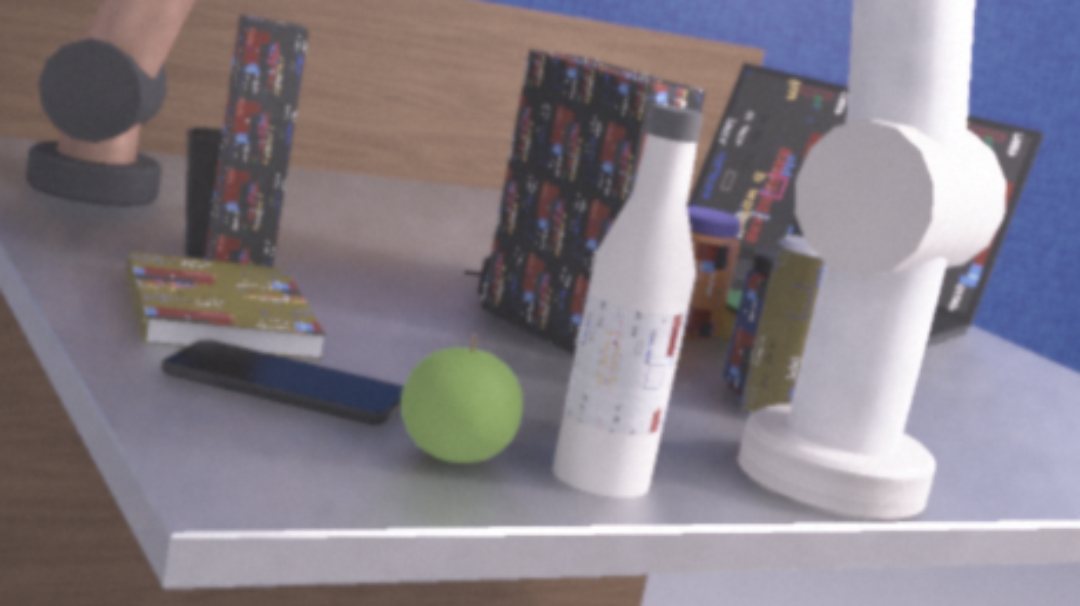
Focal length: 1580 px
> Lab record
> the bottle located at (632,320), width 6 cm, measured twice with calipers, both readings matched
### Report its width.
6 cm

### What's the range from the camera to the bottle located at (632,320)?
Approximately 95 cm

